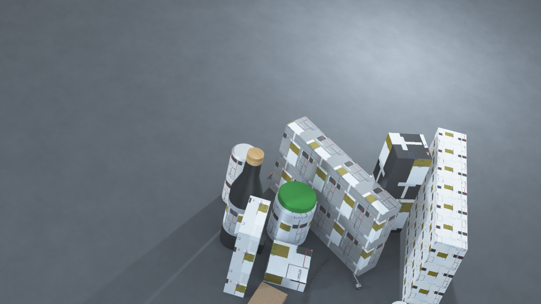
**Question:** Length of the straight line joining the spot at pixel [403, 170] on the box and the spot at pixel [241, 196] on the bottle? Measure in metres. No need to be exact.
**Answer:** 0.3 m

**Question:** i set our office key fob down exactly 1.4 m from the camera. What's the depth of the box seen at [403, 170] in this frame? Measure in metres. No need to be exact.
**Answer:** 1.6 m

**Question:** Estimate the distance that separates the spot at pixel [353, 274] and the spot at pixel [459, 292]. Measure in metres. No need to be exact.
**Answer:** 0.2 m

